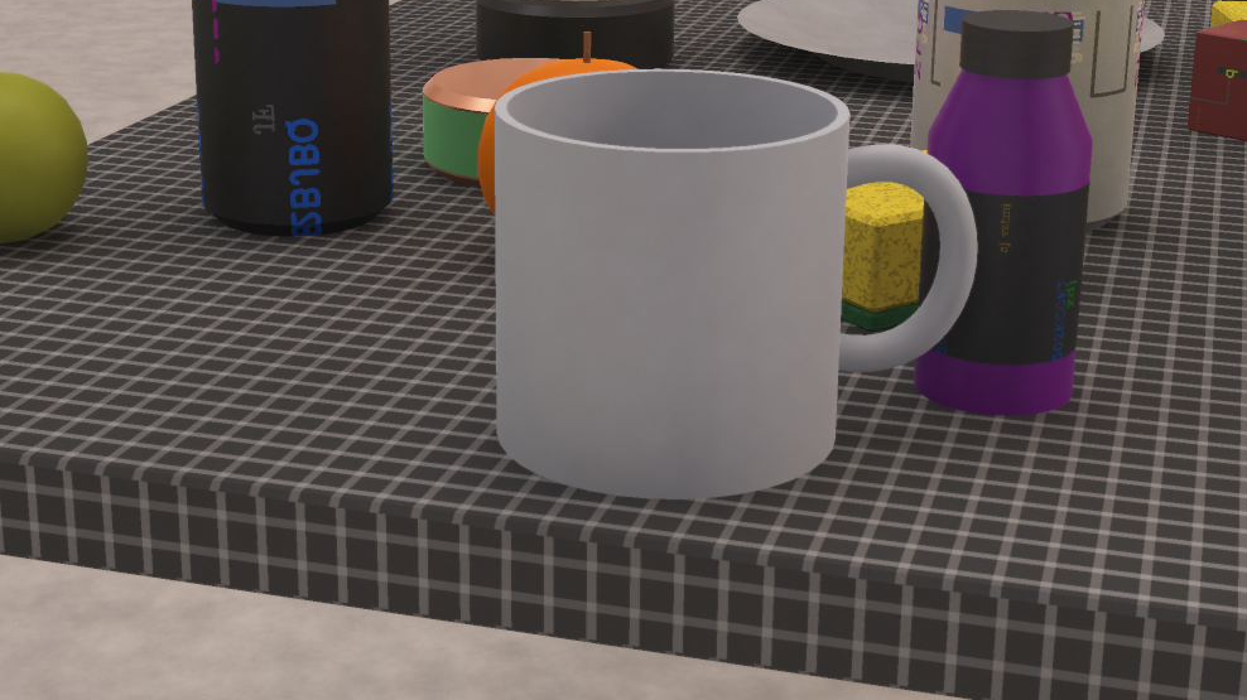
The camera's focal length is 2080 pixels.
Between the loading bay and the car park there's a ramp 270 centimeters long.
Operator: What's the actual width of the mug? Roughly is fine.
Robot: 13 centimeters
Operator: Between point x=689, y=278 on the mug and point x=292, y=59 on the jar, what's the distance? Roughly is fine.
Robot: 25 centimeters
